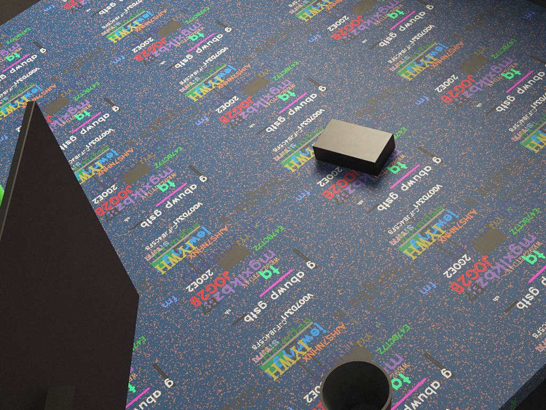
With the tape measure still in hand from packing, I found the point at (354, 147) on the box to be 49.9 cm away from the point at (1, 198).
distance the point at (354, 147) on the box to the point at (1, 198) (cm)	49.9
